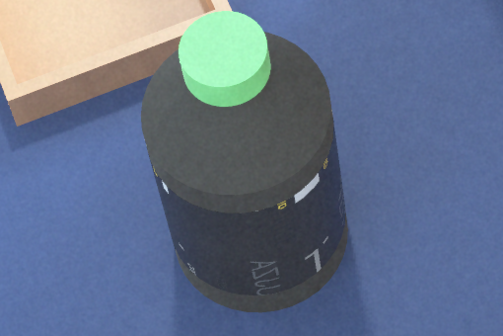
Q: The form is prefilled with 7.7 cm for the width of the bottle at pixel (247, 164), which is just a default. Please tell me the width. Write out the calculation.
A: Depth ≈ 82.0 cm
Opposite edges: (155, 175), (336, 147)
Size in pixels = sqrt((336 - 155)^2 + (175 - 147)^2) = 183 px
Focal length ≈ 2330 px
Real size = depth * size in pixels / focal length = 82.0 * 183 / 2330 = 6.4 cm
